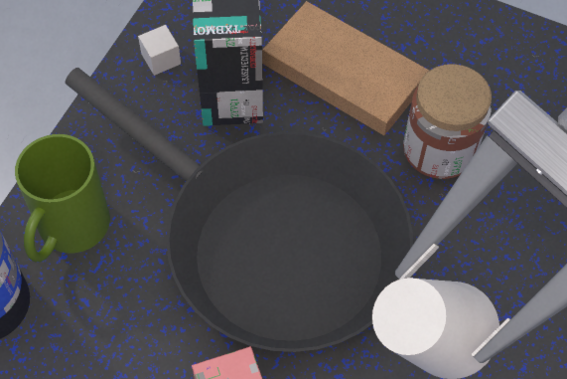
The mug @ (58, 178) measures 0.071 metres across.
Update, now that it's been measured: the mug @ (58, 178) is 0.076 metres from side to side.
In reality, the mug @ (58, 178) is 0.076 metres wide.
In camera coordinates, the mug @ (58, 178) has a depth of 1.108 metres.
